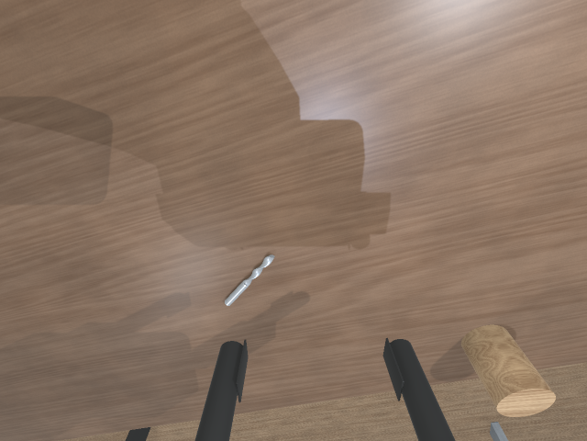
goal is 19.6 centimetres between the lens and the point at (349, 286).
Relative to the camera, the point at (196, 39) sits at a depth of 14.4 centimetres.
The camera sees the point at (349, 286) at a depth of 22.9 centimetres.
